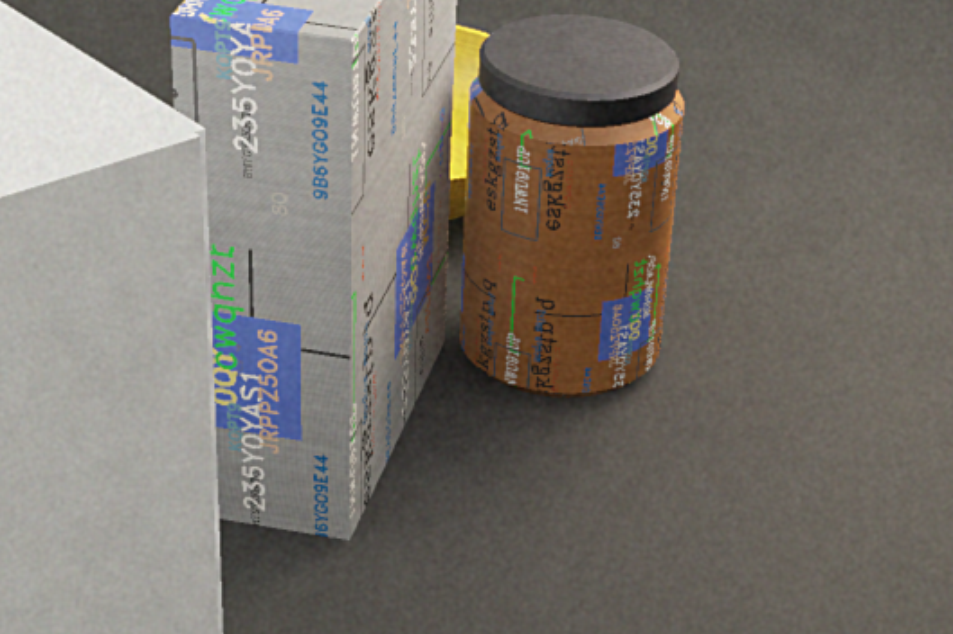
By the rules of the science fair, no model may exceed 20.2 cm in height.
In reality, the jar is 8.7 cm wide.
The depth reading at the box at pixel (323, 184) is 79.3 cm.
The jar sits 91.7 cm from the camera.
